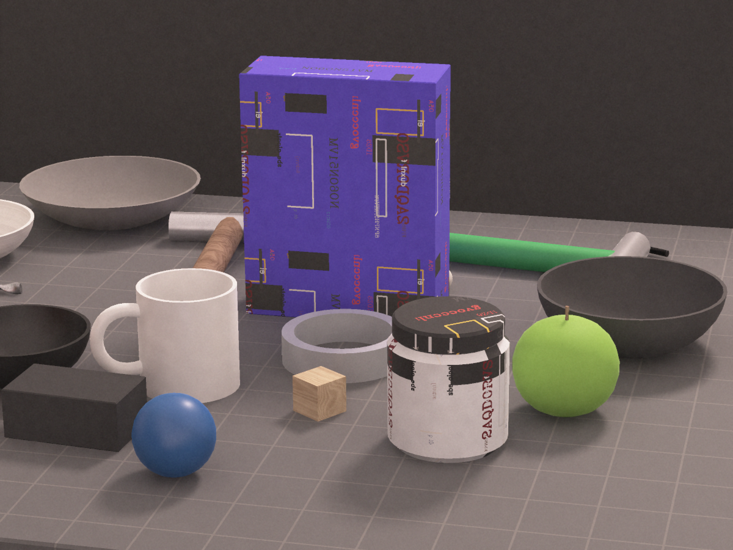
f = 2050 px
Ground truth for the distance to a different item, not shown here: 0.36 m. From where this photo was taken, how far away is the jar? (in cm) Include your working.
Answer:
True span ≈ 8.2 cm
Endpoints: (387, 379), (508, 379)
Apparent span = 508 - 387 = 121 px
Distance from the camera = focal length * true span / apparent span = 2050 * 8.2 / 121 = 138.9 cm
